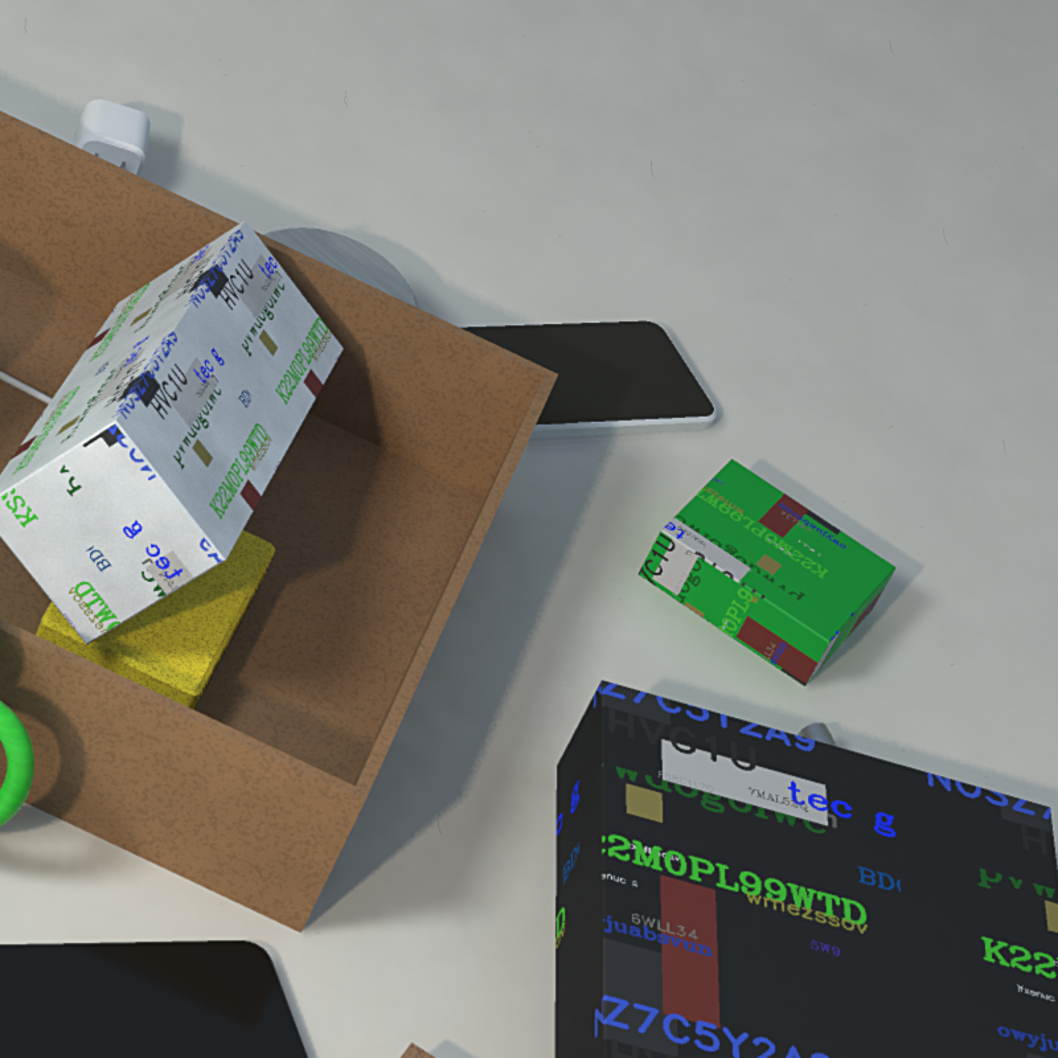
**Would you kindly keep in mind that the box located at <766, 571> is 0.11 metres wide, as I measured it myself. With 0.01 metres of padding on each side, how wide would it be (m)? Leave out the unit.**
0.13

